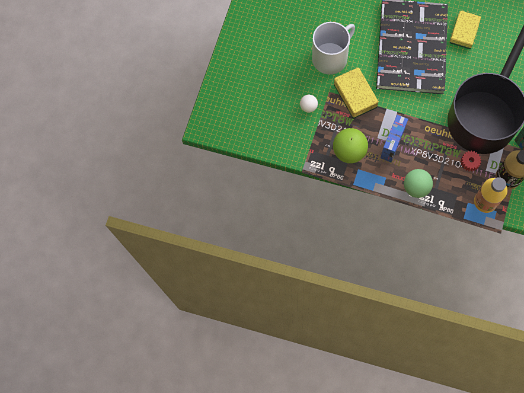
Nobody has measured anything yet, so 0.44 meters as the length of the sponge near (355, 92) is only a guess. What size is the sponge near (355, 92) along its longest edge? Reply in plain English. 0.11 meters end to end.
